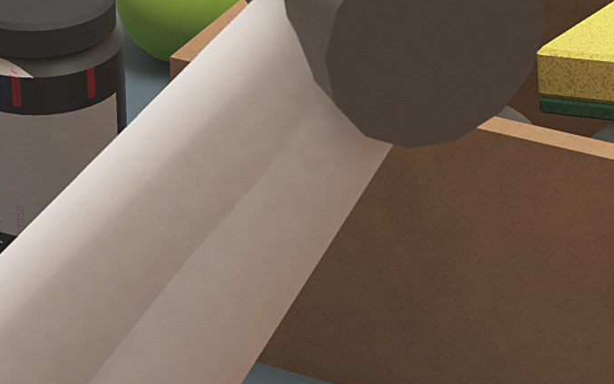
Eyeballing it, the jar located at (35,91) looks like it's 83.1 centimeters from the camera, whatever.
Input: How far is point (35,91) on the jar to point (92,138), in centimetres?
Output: 3.2
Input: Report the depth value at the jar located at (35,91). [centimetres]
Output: 89.2
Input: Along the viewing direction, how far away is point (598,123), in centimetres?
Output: 100.9
